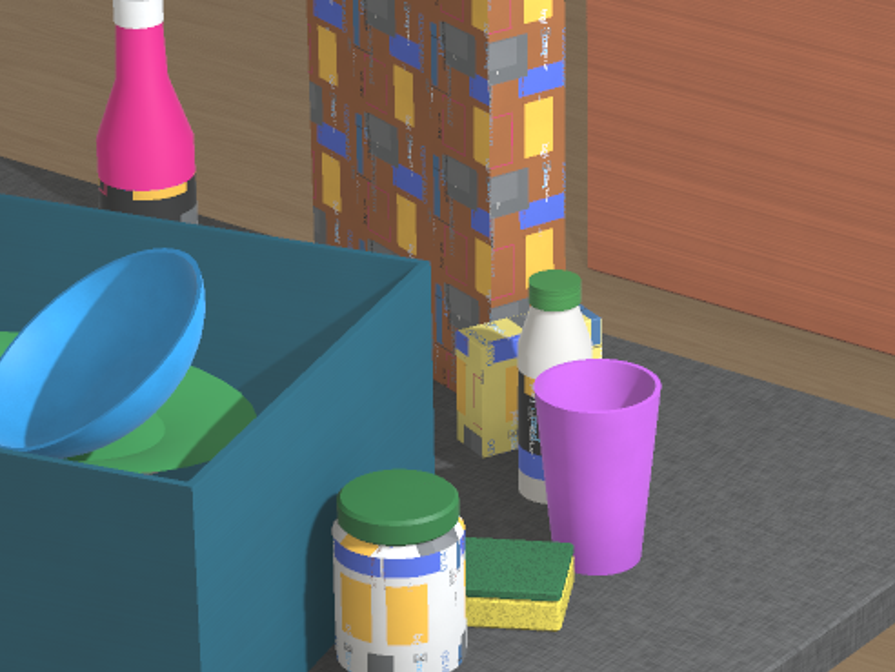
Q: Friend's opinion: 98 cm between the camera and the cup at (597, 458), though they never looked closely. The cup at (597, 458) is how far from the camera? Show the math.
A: True span ≈ 12.1 cm
Endpoints: (596, 359), (596, 574)
Apparent span = 574 − 359 = 215 px
Focal length ≈ 4360 px
Distance = focal length × true span ÷ apparent span = 4360 × 12.1 ÷ 215 = 245.4 cm
